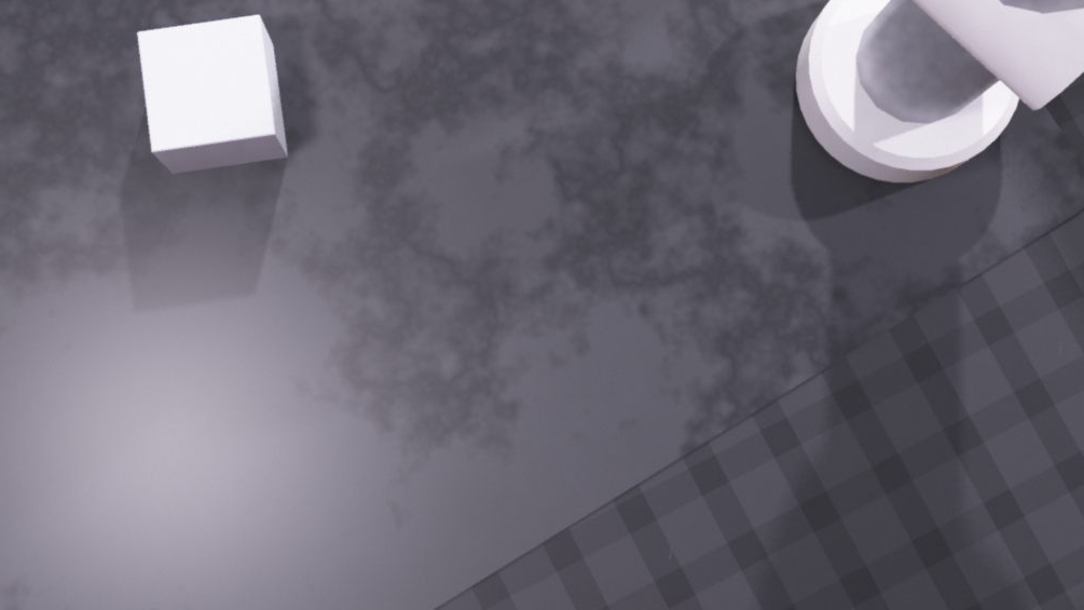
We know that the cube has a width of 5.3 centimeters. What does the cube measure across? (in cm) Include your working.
Physical size ≈ 5.3 cm (your figure)
No estimate is needed, so the answer is 5.3 cm.
